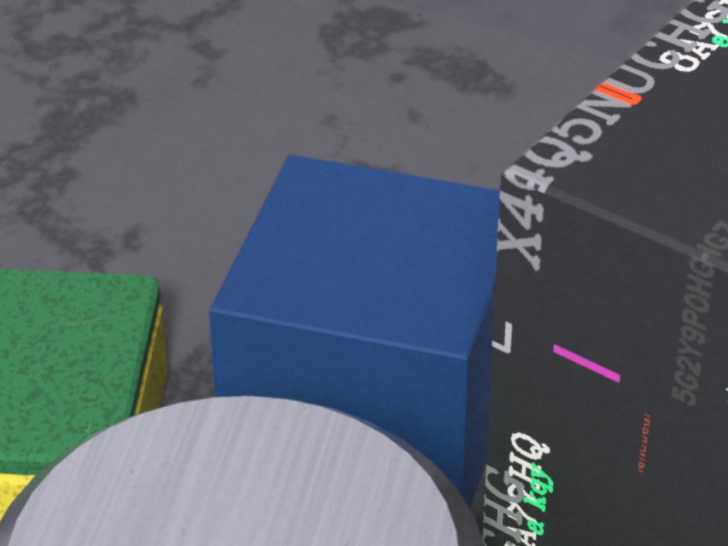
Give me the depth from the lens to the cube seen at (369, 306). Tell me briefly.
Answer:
Looks like 16 inches.
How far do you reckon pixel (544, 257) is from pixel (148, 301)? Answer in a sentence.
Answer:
I get 7.2 inches.
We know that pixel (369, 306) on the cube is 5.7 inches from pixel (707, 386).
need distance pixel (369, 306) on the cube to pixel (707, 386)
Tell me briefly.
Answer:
Based on your figure, 5.7 inches.
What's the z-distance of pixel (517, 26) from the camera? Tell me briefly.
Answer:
86.9 inches.
